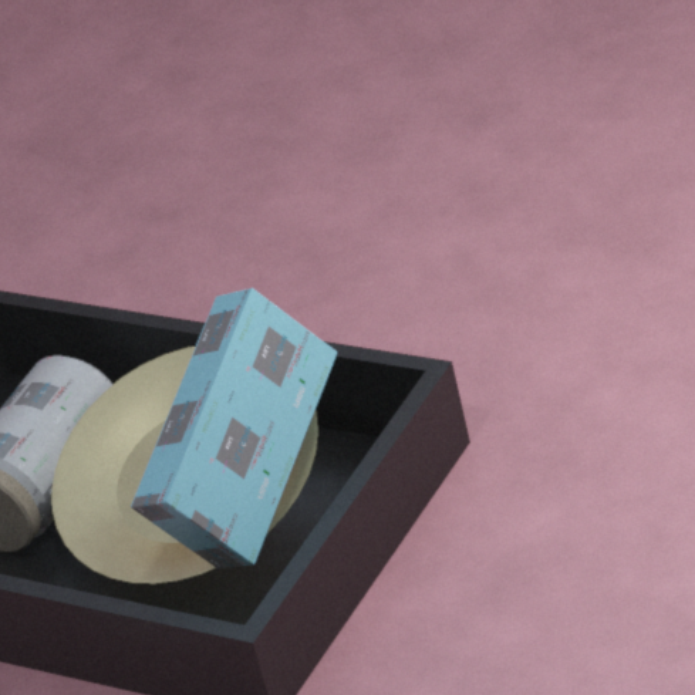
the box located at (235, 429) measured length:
18 centimetres
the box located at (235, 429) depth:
253 centimetres
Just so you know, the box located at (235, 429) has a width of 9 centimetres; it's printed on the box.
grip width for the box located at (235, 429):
9 centimetres
